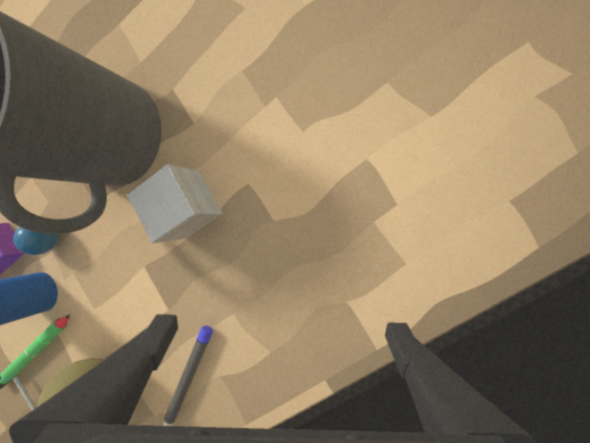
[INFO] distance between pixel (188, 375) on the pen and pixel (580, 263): 981 mm
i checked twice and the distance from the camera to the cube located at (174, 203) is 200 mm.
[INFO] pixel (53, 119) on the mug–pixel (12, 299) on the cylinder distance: 175 mm
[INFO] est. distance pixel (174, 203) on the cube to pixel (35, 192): 186 mm
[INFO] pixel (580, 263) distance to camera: 792 mm
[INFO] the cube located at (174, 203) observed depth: 200 mm
